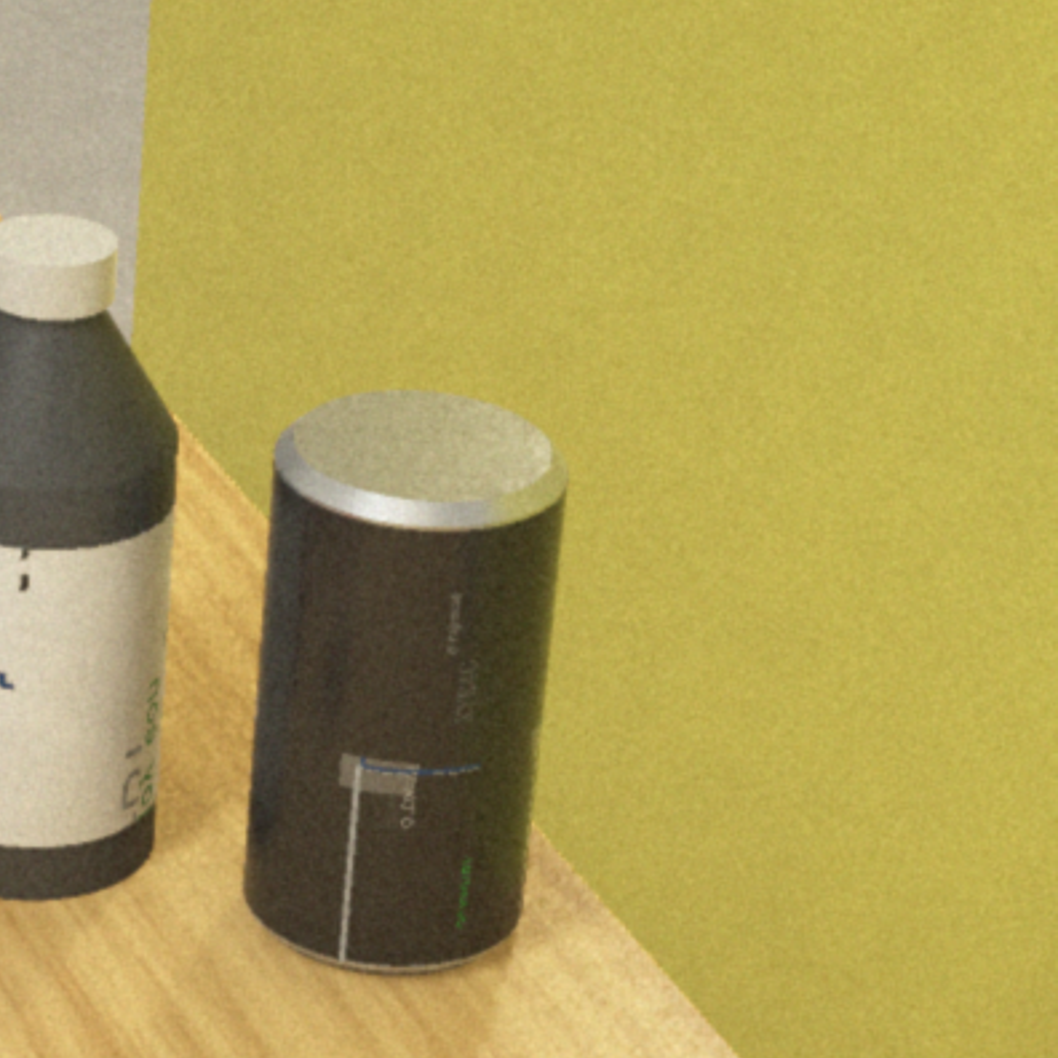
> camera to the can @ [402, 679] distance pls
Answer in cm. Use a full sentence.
The z-distance from the camera to the can @ [402, 679] is 100.9 centimeters.
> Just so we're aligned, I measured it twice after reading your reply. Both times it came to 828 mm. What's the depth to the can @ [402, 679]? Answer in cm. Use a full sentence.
Relative to the camera, the can @ [402, 679] sits at a depth of 82.8 centimeters.
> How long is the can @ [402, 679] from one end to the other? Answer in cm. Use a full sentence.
The longest visible dimension of the can @ [402, 679] is 10.9 centimeters.
